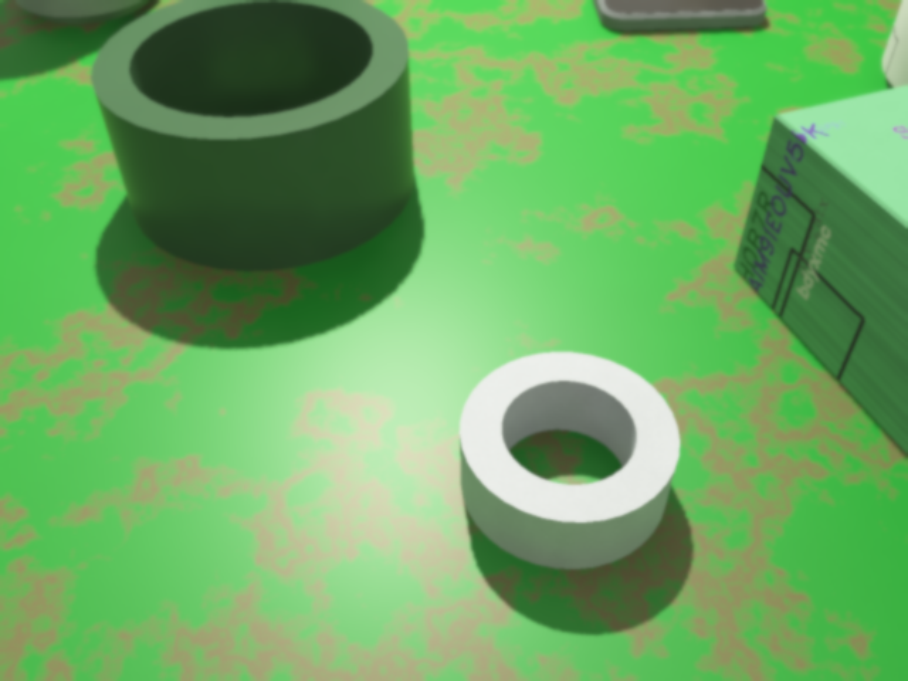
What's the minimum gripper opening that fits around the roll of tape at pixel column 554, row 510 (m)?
Approx. 0.05 metres.
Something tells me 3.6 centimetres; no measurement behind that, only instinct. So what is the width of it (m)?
Approx. 0.05 metres.
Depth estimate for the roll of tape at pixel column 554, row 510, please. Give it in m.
Approx. 0.2 metres.
